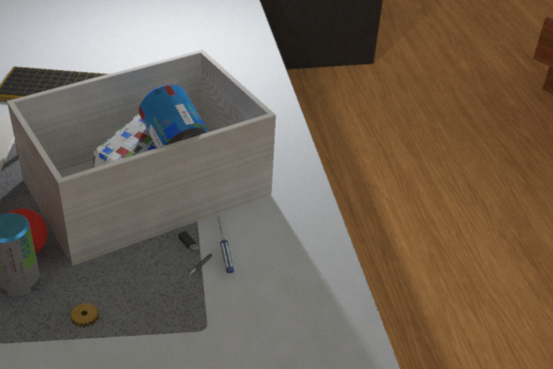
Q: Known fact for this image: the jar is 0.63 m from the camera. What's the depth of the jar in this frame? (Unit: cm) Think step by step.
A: Distance from the camera ≈ 63.0 cm (given)
There's nothing to calculate: the depth is 63.0 cm.
